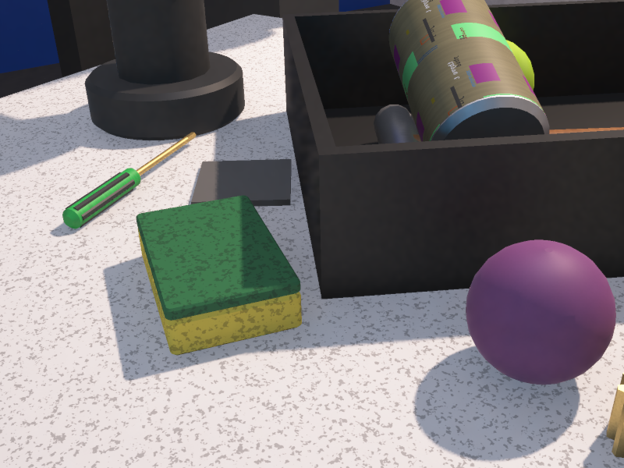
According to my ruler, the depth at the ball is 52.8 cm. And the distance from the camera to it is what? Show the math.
Distance from the camera = 52.8 cm (as stated)
There's nothing to calculate: the depth is 52.8 cm.
